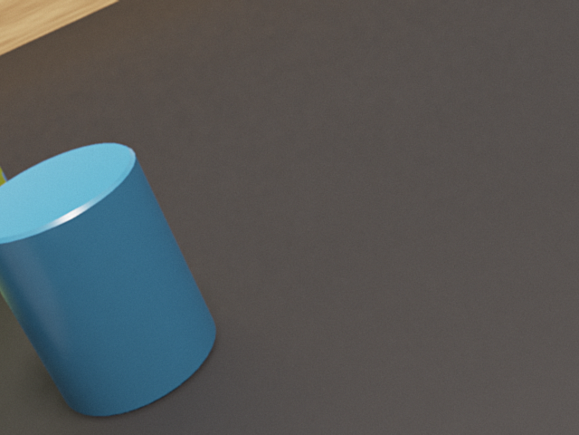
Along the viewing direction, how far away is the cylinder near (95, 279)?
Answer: About 268 millimeters
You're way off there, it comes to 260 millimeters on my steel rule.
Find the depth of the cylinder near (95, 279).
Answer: 260 millimeters
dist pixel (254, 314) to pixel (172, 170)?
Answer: About 153 millimeters
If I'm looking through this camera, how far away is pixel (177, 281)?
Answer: About 282 millimeters
